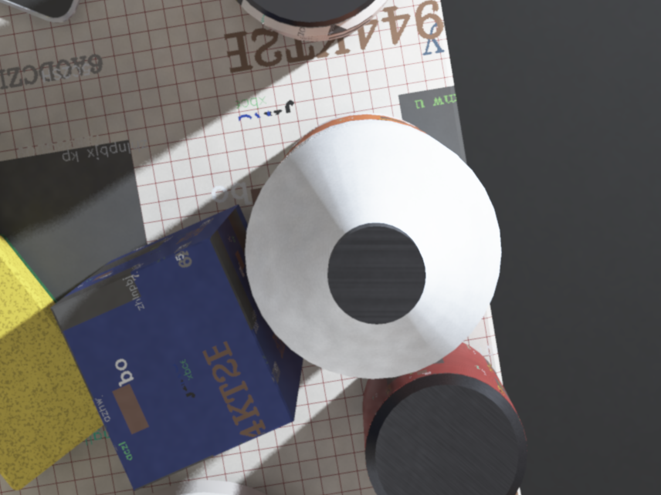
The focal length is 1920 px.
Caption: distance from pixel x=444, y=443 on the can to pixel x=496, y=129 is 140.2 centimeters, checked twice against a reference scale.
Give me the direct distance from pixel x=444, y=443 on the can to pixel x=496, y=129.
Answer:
140.2 centimeters
